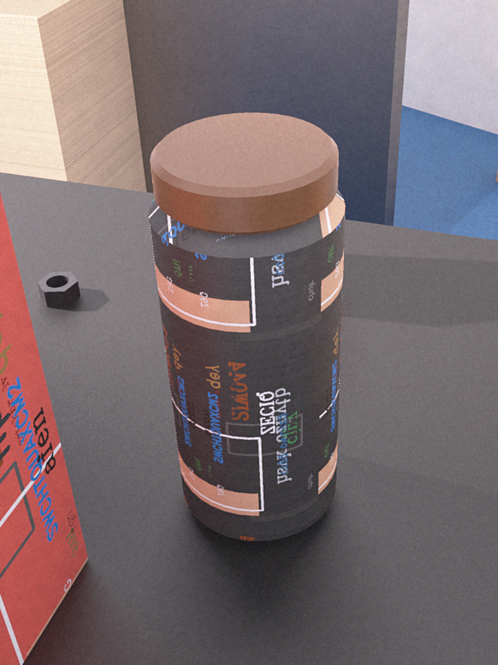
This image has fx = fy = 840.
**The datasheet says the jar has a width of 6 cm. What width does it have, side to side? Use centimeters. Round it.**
6

